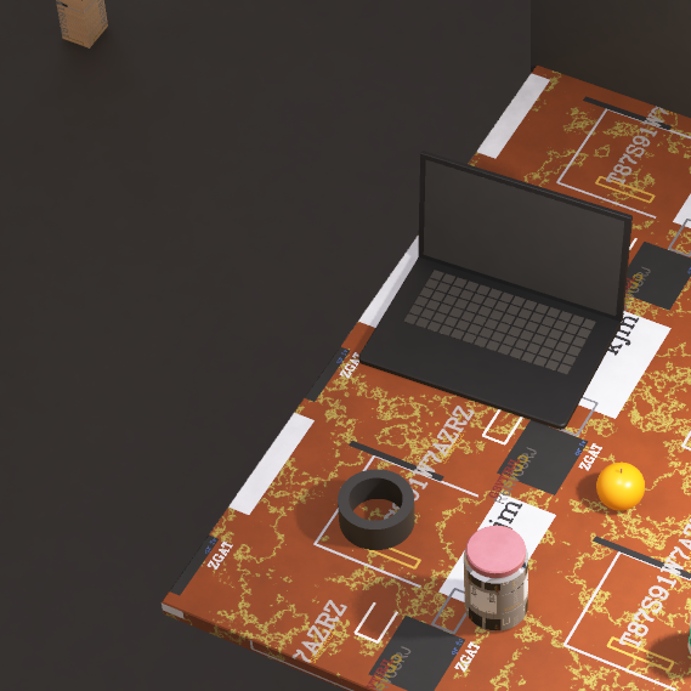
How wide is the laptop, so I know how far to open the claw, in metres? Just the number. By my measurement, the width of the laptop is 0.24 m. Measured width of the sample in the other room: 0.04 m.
0.24
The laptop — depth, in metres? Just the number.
3.17
